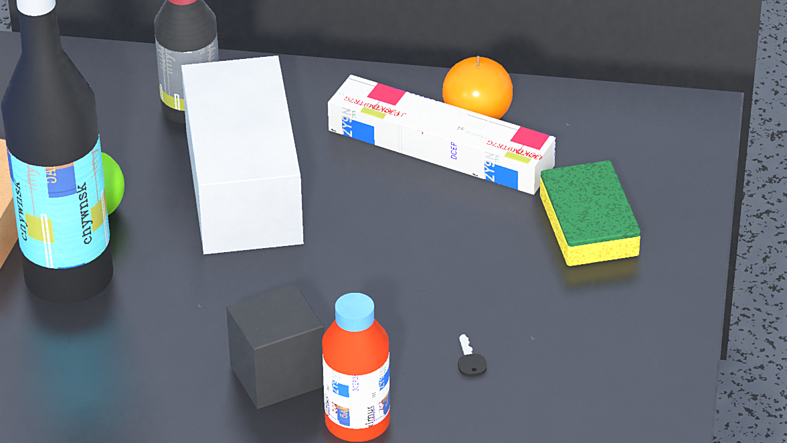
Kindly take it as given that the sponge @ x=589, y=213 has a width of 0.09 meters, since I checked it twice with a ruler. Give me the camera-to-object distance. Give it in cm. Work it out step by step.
Real size ≈ 9.0 cm, as given
Endpoints: (553, 227), (626, 198)
Size in pixels = sqrt((626 - 553)^2 + (227 - 198)^2) = 79 px
Focal length ≈ 2750 px
Depth = focal length * real size / size in pixels = 2750 * 9.0 / 79 = 313.3 cm
